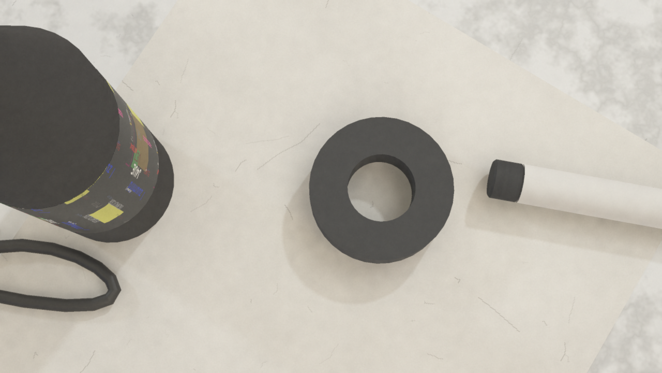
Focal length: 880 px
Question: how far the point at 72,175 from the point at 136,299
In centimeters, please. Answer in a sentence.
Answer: The direct distance between the point at 72,175 and the point at 136,299 works out to 14.2 cm.

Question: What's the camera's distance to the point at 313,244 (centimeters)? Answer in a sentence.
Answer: The camera sees the point at 313,244 at a depth of 42.6 cm.

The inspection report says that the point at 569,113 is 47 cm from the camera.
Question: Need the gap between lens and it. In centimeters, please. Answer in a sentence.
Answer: The distance between the lens and the point at 569,113 is 47 cm.

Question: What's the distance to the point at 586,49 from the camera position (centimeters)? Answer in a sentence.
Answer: The range from the camera to the point at 586,49 is 47.6 cm.

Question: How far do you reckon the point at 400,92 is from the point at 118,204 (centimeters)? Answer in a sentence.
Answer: The vector from the point at 400,92 to the point at 118,204 has a length of 16.8 cm.

